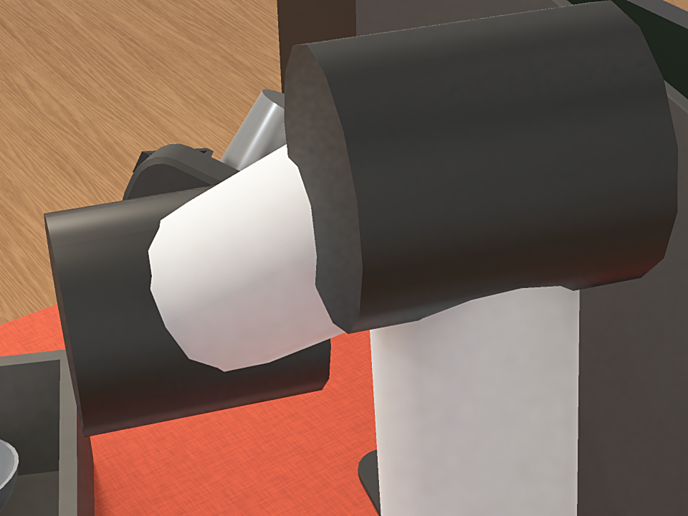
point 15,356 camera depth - 118.1 centimeters
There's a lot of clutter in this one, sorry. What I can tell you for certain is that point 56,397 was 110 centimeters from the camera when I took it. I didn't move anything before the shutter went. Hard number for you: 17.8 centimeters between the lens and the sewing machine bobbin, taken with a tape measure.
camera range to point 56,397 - 110 centimeters
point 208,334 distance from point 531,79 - 17.7 centimeters
